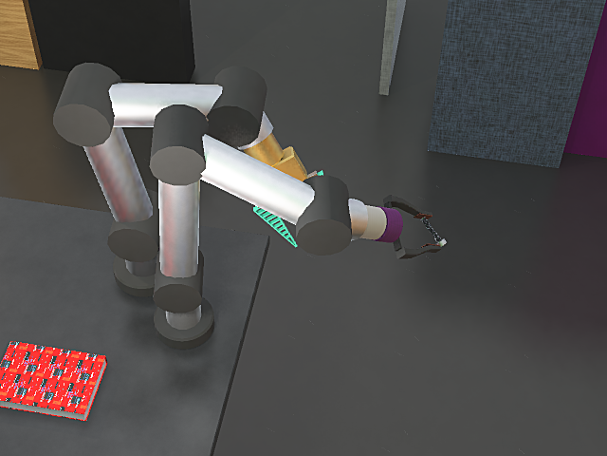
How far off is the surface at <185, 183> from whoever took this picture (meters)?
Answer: 1.68 meters
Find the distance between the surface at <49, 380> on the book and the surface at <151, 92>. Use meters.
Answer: 0.59 meters
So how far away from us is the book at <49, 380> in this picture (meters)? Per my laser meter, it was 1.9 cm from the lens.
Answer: 1.9 cm can't be right. It looks like about 1.94 meters.
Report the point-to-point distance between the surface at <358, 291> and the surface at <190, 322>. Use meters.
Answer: 1.23 meters
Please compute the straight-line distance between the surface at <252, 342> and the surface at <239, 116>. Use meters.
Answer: 1.33 meters
